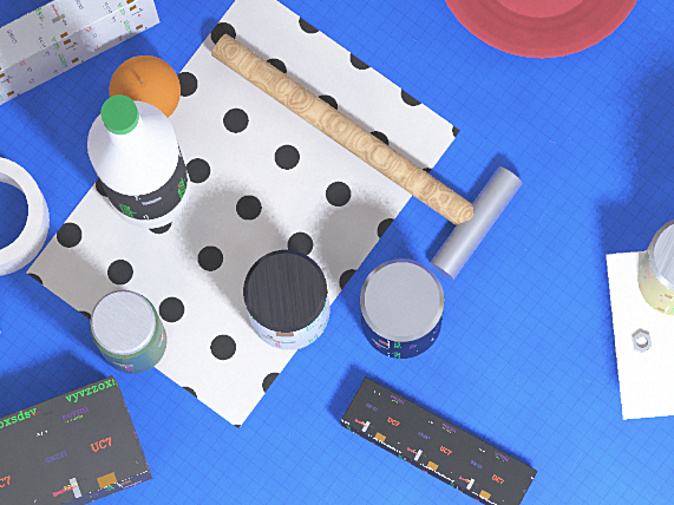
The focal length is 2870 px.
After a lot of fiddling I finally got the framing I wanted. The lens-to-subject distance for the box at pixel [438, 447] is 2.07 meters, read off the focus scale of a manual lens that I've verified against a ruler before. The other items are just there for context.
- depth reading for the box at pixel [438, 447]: 2.07 meters
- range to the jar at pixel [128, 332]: 2.02 meters
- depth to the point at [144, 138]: 1.95 meters
